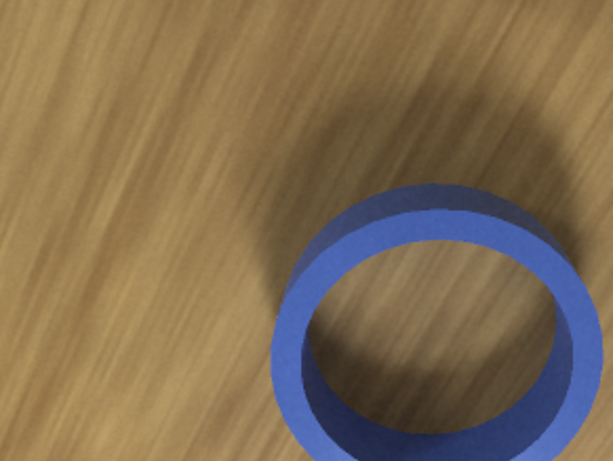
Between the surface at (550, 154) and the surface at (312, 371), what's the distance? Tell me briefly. Approximately 95 millimetres.
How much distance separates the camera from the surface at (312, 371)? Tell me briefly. Depth: 240 millimetres.
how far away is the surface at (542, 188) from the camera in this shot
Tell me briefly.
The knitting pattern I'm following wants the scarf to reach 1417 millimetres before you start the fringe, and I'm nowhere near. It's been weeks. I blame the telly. It's about 222 millimetres away.
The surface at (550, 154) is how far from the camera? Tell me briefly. The depth is 218 millimetres.
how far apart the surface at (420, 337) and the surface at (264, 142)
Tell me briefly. They're about 76 millimetres apart.
